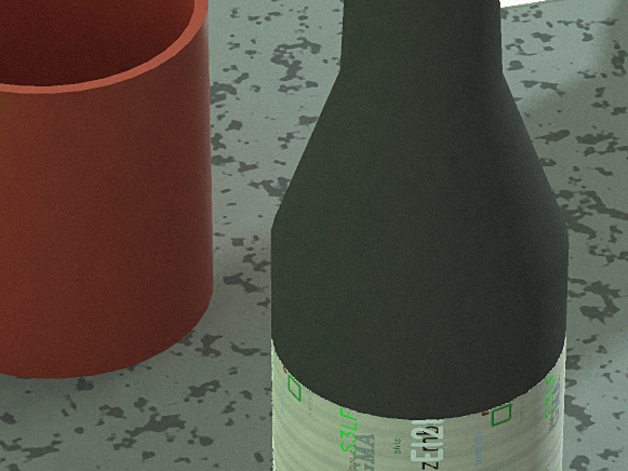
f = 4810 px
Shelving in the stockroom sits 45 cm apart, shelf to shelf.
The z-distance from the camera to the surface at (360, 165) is 94 cm.
